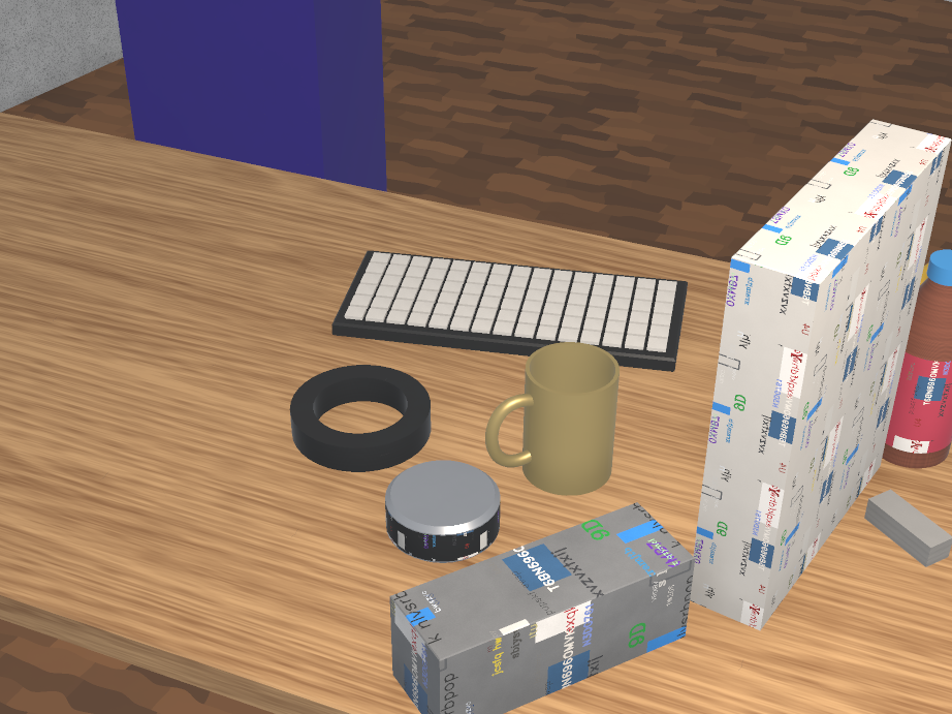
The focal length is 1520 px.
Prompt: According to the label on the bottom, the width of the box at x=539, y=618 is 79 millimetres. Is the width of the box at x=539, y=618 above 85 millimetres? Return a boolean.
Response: False

